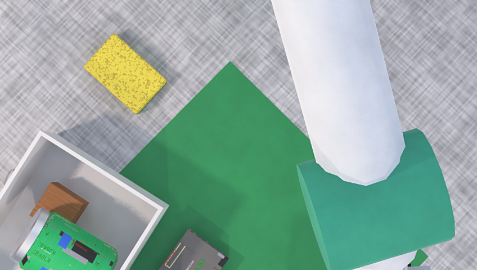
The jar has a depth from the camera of 4.3 feet.
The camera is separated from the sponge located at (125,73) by 4.7 feet.
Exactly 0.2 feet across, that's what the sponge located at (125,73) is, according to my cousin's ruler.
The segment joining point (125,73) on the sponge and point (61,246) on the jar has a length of 0.8 feet.
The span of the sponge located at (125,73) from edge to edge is 0.2 feet.
